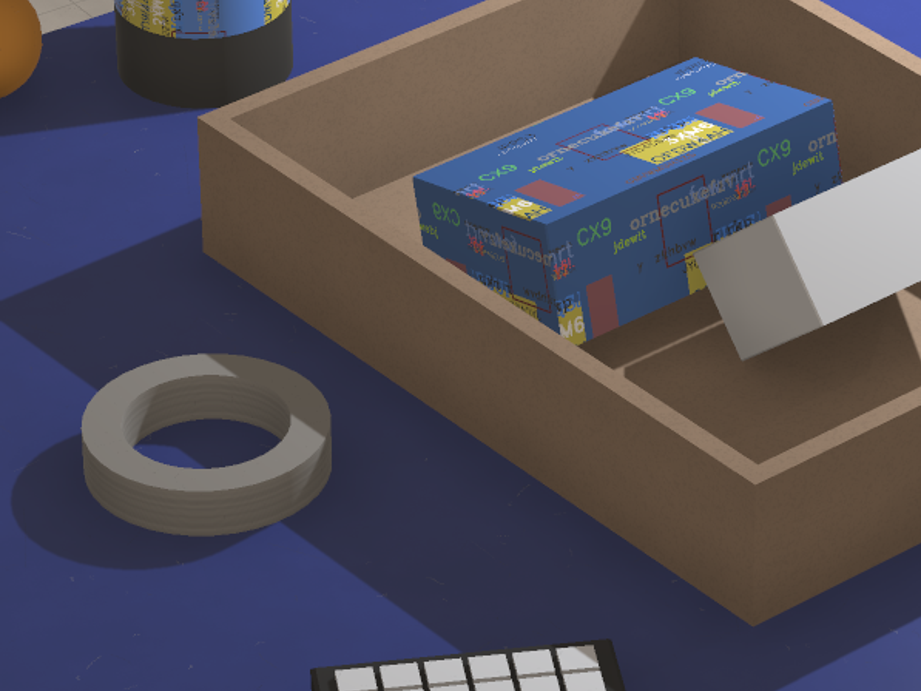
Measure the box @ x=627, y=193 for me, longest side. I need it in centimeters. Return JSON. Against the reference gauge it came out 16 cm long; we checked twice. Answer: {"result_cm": 16}
